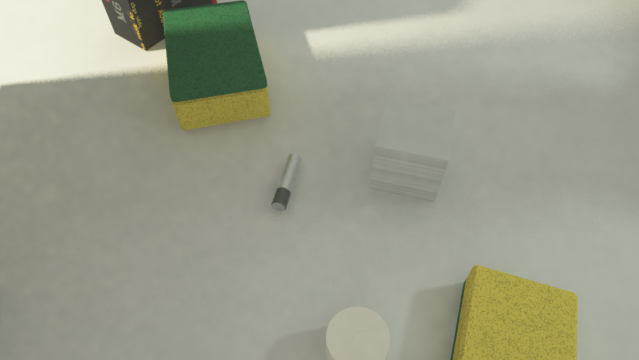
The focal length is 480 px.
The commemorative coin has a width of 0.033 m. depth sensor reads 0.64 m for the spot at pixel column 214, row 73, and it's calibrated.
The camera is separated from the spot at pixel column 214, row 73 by 0.64 m.
